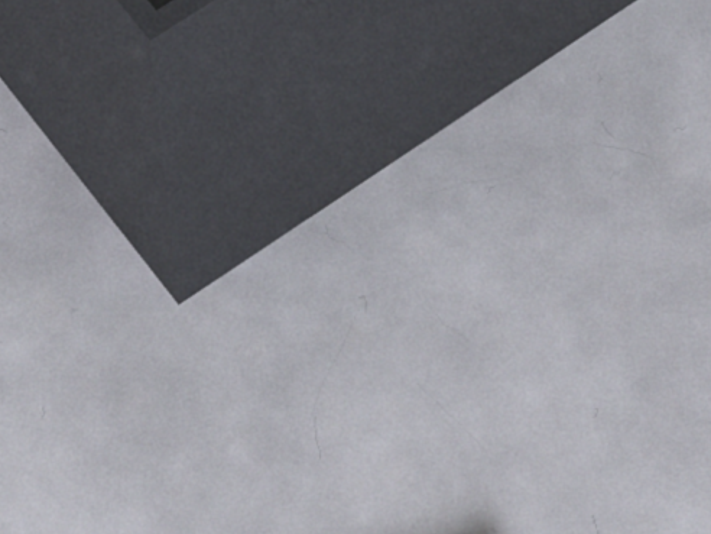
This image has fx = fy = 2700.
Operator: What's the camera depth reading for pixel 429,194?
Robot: About 0.886 meters
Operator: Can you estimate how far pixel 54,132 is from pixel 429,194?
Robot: About 0.125 meters
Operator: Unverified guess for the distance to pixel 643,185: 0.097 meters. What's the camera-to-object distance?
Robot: About 0.889 meters
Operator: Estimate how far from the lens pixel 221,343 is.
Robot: About 0.863 meters
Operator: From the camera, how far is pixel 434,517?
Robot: About 0.839 meters
